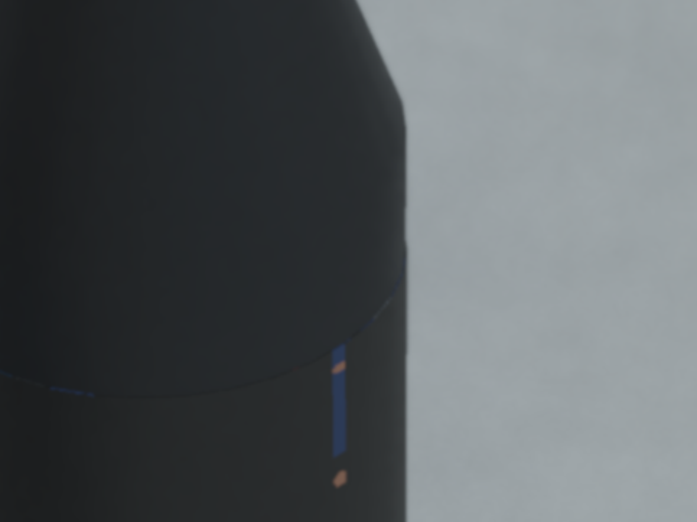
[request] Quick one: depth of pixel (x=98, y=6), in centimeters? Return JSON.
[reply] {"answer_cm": 36.2}
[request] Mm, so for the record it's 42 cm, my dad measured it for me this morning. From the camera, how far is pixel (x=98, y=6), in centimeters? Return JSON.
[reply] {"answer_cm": 42}
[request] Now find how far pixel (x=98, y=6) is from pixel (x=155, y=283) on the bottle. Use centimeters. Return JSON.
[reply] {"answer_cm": 2.8}
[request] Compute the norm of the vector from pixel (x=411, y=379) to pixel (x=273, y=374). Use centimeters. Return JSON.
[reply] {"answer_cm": 15.1}
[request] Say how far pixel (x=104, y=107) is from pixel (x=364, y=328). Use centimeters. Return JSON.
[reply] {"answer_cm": 4}
